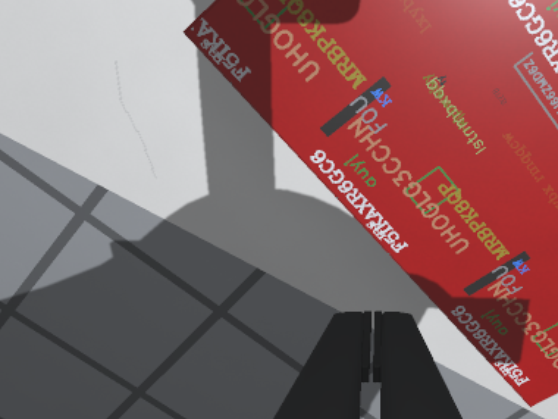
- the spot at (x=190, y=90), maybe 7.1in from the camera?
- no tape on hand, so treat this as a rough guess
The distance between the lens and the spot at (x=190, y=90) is 7.6in.
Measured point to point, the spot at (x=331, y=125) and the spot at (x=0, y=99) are 4.6in apart.
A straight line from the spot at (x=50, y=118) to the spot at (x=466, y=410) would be 7.1in long.
